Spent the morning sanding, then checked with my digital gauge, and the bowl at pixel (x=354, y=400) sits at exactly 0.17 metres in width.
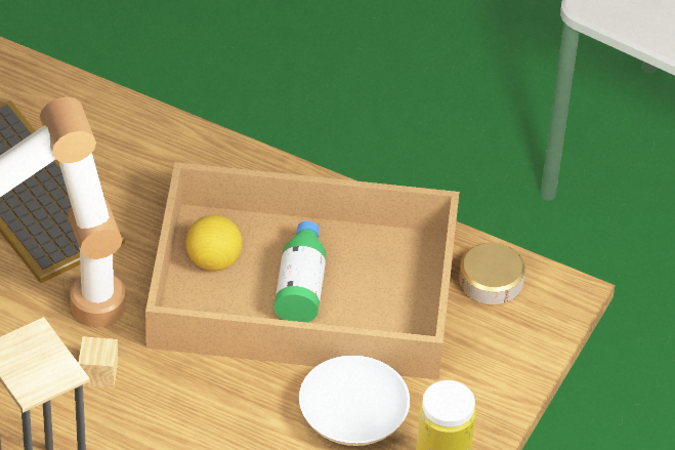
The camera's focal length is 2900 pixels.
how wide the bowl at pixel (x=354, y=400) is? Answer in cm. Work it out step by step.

Actual size ≈ 17.0 cm (from the question)
So the width is 17.0 cm.
